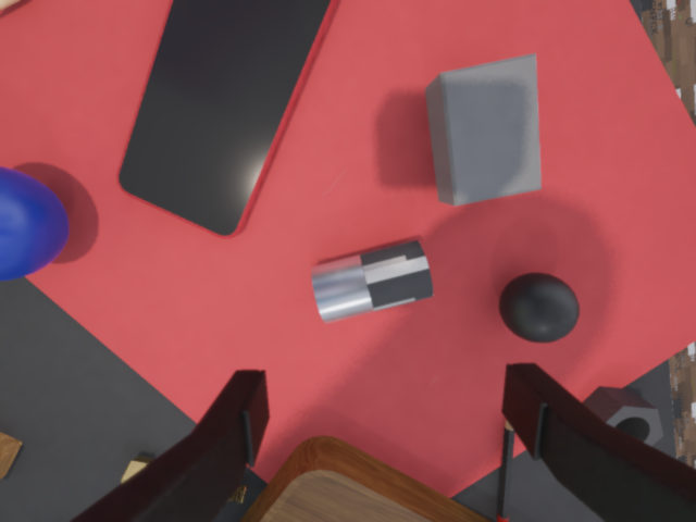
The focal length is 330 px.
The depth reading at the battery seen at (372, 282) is 0.169 meters.
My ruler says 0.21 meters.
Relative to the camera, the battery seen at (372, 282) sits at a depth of 0.21 meters.
